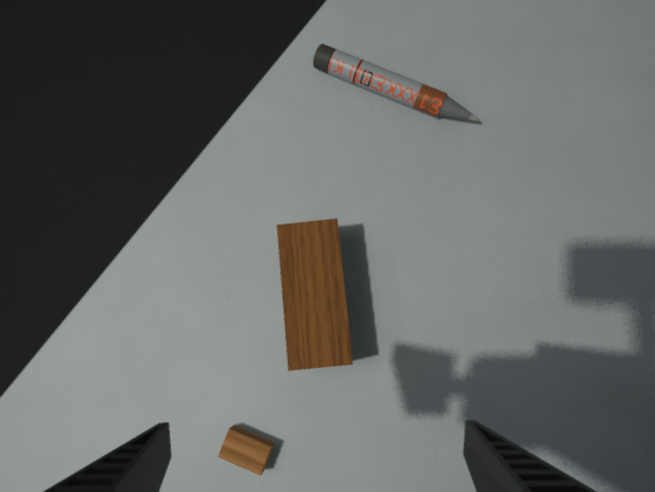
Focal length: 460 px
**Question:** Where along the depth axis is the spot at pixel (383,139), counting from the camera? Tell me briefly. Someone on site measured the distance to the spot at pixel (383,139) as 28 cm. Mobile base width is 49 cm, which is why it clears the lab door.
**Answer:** It's 28 cm away.

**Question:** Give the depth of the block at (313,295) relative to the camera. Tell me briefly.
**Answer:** It's 23.1 cm away.

